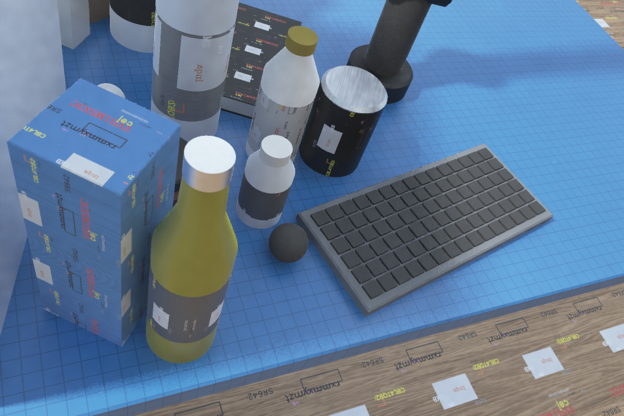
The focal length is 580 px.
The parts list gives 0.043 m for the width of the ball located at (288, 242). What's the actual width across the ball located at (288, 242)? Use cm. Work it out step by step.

Actual size = 4.3 cm (as stated)
So the width is 4.3 cm.
